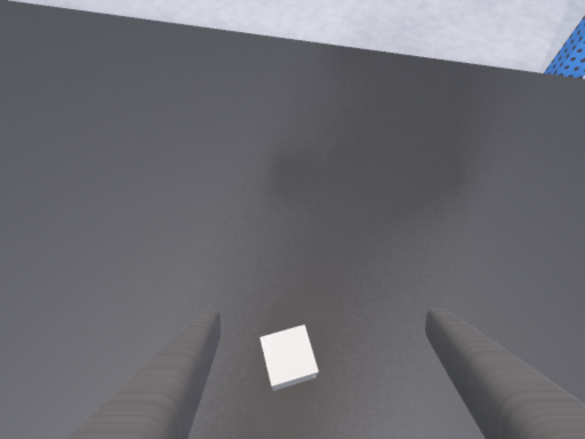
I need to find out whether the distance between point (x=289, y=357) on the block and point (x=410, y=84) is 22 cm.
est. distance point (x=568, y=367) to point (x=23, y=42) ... 56.7 cm
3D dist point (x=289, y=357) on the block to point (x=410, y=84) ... 29.2 cm
